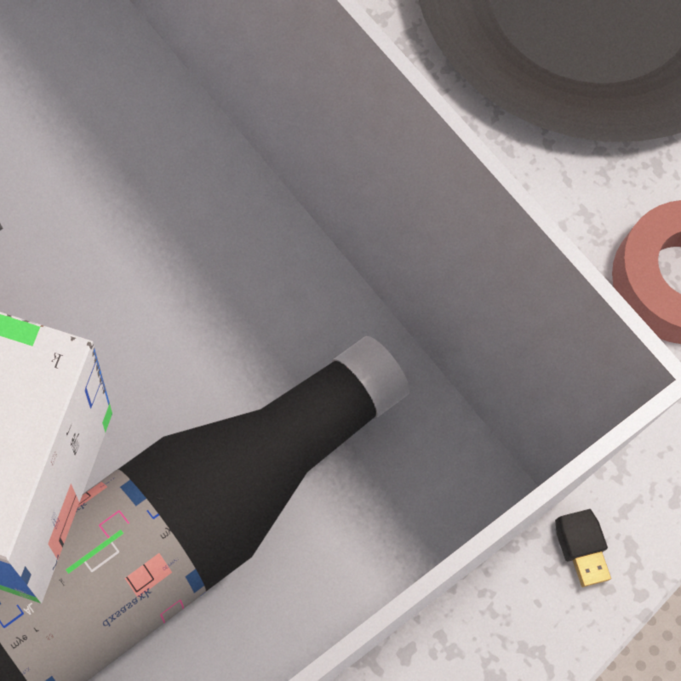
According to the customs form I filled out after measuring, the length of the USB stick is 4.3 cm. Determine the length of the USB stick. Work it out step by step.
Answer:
Physical span: about 4.3 cm (given)
No estimate is needed, so the answer is 4.3 cm.
